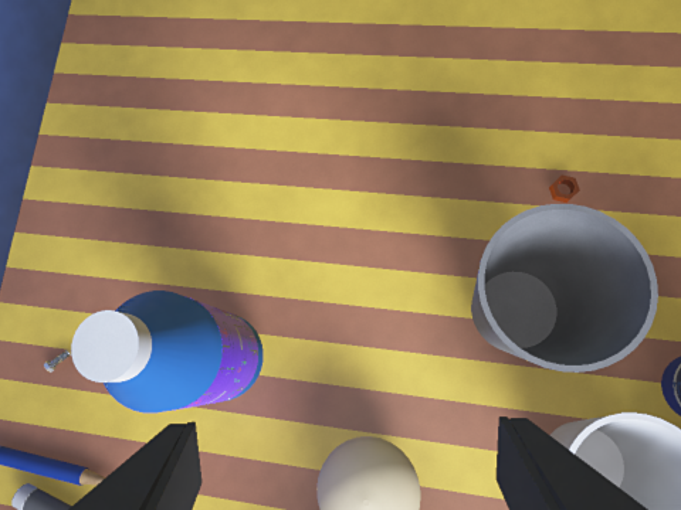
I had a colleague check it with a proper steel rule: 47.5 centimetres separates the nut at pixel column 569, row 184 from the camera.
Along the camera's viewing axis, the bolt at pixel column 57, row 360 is 47.8 centimetres out.
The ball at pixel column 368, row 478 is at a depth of 37.1 centimetres.
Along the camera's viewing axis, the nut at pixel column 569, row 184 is 47.5 centimetres out.
